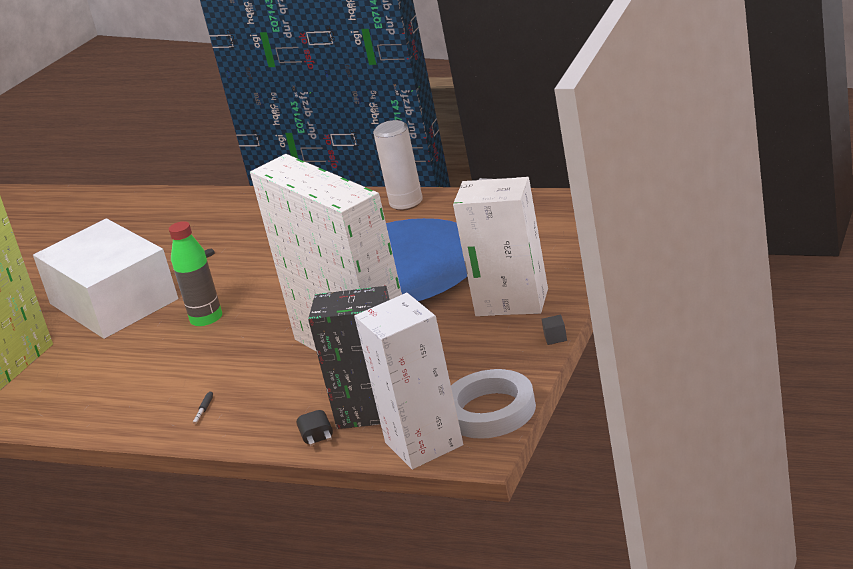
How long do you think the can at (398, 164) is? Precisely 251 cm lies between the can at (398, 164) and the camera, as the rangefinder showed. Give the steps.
Depth = 251.0 cm (your figure)
Edges: (388, 121), (407, 209)
Size in pixels = √((407 − 388)² + (209 − 121)²) = 90 px
Focal length ≈ 1630 px
Physical size = depth × size in pixels ÷ focal length = 251.0 × 90 ÷ 1630 = 13.9 cm
